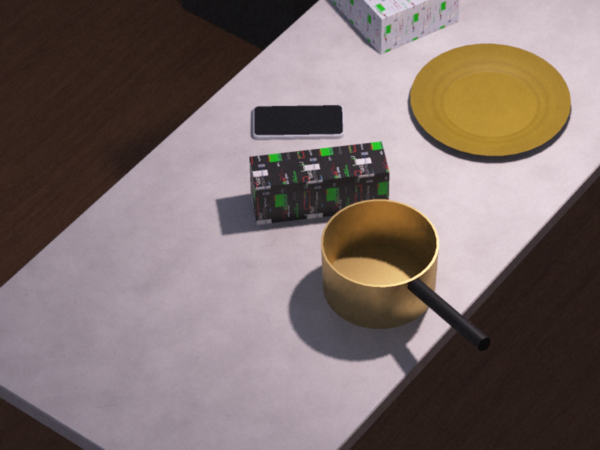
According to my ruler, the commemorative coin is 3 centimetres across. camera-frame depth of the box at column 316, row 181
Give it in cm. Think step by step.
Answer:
True size ~ 10.2 cm
Edges: (316, 148), (323, 216)
Apparent size = sqrt((323 - 316)**2 + (216 - 148)**2) = 68 px
Focal length ~ 2390 px
Distance from the camera = focal length * true size / apparent size = 2390 * 10.2 / 68 = 358.5 cm
